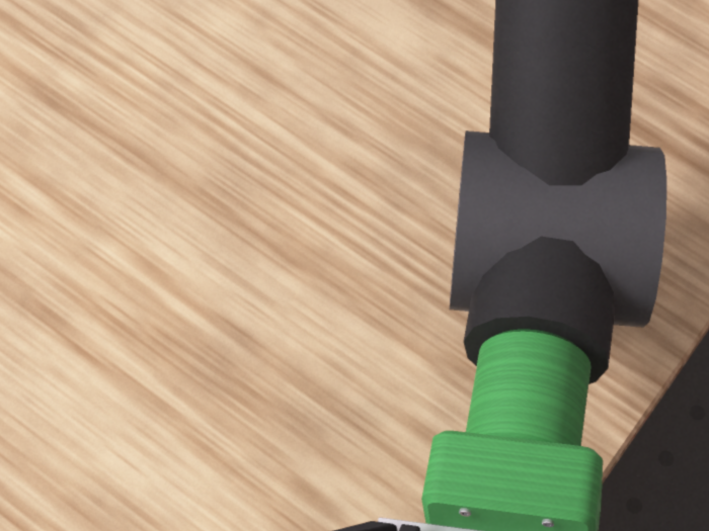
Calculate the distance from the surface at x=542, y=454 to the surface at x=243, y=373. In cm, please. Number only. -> 21.4
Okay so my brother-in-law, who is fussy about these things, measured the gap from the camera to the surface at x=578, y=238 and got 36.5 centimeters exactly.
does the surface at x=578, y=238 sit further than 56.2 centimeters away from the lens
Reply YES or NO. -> NO
